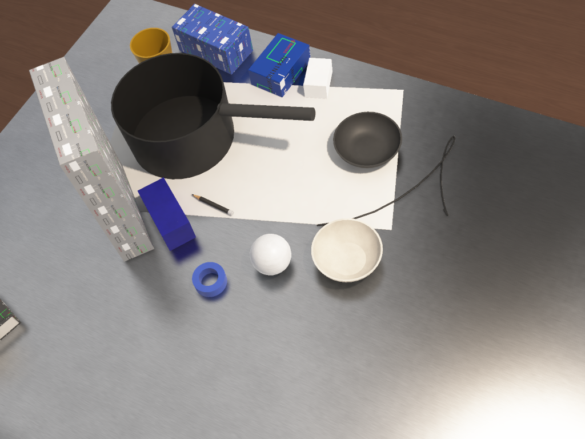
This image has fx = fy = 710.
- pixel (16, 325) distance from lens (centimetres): 116.5
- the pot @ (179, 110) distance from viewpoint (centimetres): 135.8
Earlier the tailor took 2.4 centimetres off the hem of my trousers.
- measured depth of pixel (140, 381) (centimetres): 109.5
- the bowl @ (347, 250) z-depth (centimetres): 116.9
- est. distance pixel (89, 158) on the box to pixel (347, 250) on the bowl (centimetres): 43.6
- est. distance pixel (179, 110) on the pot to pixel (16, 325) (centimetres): 48.8
